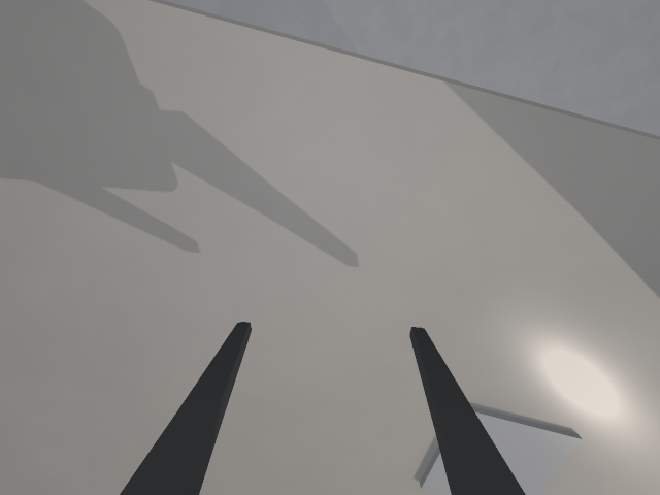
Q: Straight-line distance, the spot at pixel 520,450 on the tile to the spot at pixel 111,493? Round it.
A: Roughly 29cm.
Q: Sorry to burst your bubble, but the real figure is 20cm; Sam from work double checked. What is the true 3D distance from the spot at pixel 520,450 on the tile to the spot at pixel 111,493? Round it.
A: Straight line: 20cm.
